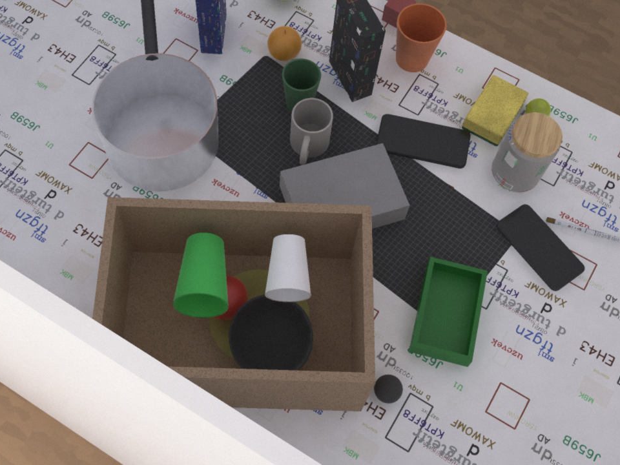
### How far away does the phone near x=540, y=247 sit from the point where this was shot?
134.5 cm

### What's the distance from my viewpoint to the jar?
128.6 cm

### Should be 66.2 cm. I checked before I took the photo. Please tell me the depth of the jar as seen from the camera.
66.2 cm

